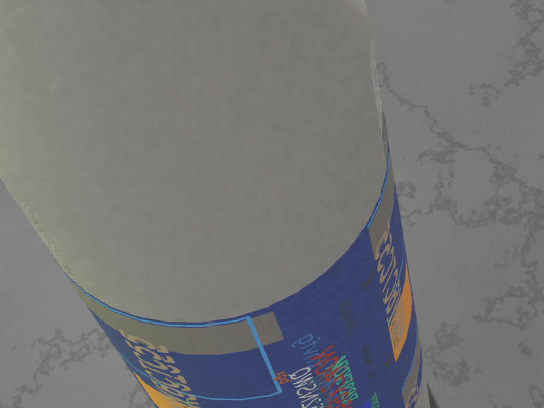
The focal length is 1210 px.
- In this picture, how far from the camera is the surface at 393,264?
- Estimated at 269 mm.
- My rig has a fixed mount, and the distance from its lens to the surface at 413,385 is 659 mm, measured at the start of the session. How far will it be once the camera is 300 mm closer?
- Going by the figure you gave, it's 359 mm.
